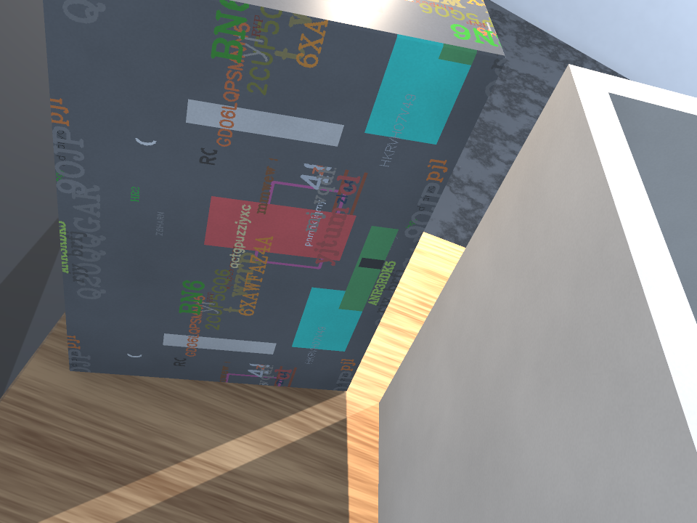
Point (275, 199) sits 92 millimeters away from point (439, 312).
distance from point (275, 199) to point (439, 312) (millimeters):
92
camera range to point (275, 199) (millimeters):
269
